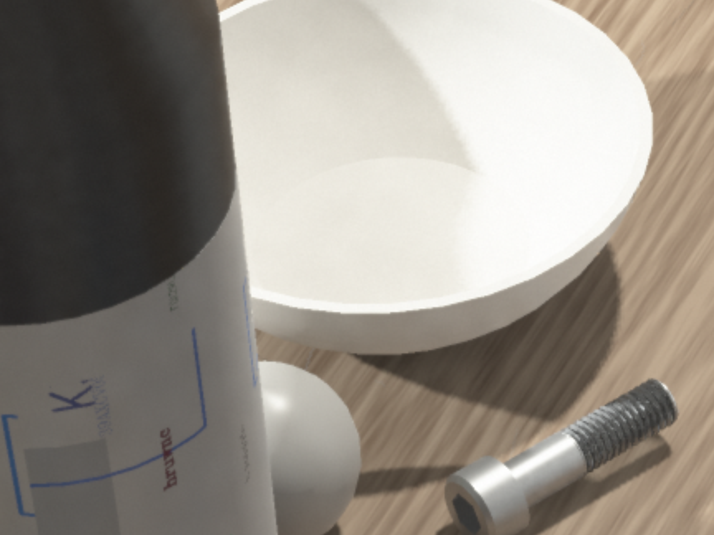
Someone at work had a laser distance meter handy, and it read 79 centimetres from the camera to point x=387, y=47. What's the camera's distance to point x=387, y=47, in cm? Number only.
79
